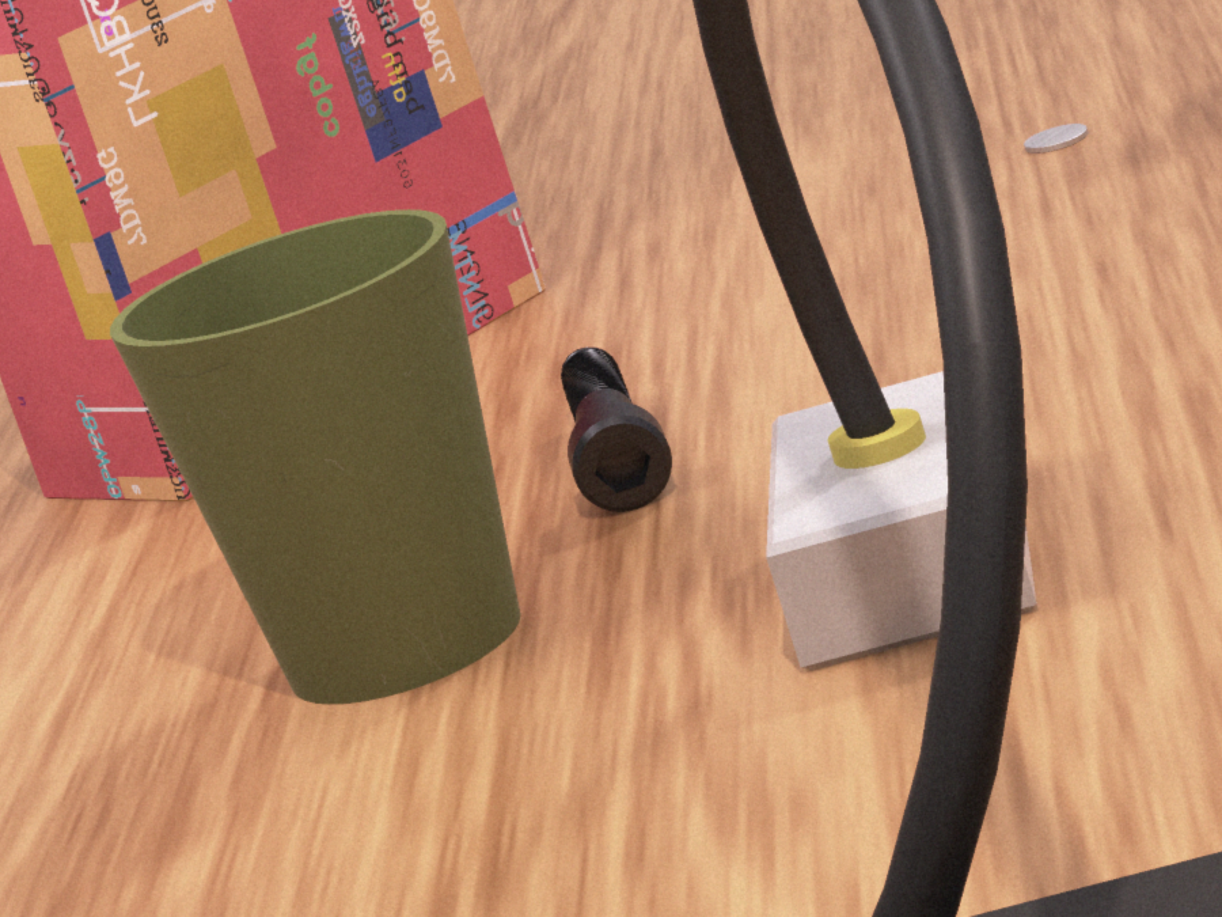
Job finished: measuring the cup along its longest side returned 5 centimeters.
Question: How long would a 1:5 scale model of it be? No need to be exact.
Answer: 1 centimeter

